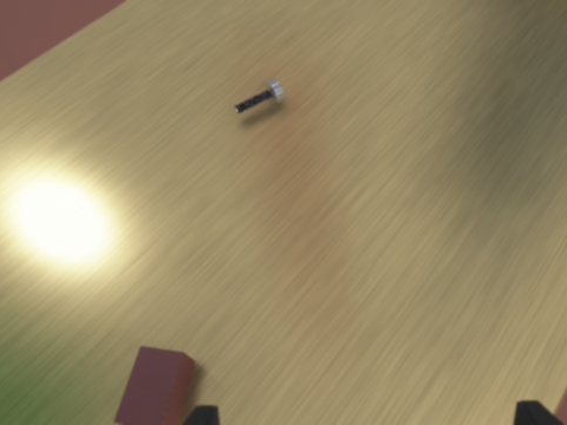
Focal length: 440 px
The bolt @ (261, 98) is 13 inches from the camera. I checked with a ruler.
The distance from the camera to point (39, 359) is 10 inches.
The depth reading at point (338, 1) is 16 inches.
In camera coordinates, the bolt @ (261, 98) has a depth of 13 inches.
